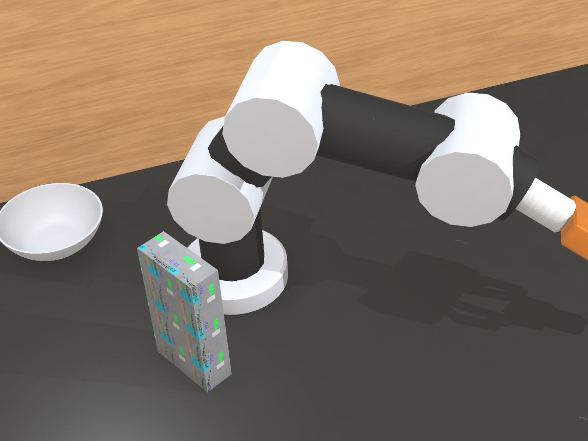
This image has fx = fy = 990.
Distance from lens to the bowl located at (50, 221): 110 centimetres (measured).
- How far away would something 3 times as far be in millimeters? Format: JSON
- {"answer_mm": 3300}
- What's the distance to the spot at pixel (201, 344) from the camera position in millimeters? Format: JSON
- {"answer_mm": 872}
